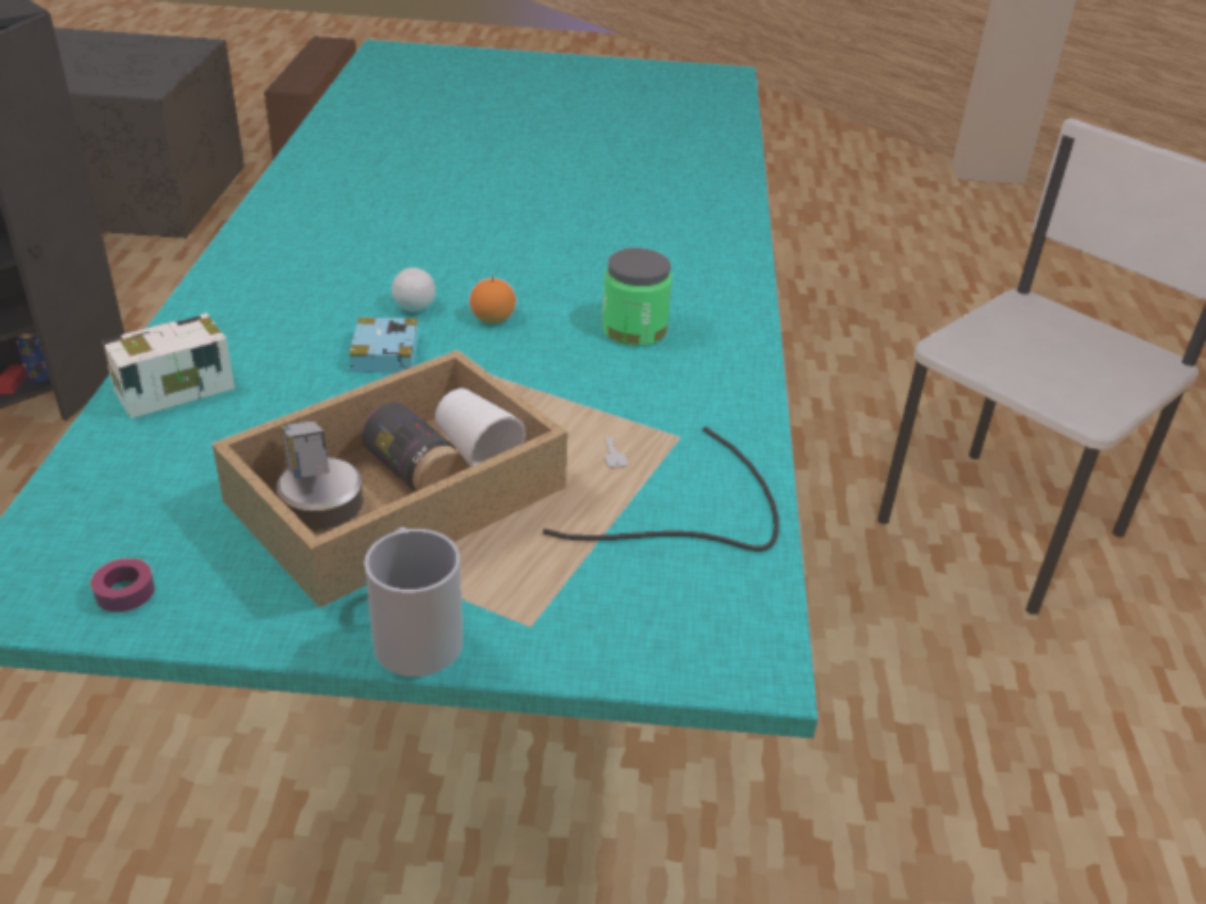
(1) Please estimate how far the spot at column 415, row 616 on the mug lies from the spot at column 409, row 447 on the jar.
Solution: ~10.3in.
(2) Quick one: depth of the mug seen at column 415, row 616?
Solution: ~39in.
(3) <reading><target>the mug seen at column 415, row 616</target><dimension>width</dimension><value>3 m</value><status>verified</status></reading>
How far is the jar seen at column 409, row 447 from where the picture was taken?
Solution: ~47.4in.
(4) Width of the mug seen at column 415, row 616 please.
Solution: That 3 m doesn't fit this picture. I'd estimate 3in.
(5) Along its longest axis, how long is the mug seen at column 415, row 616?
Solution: ~5in.
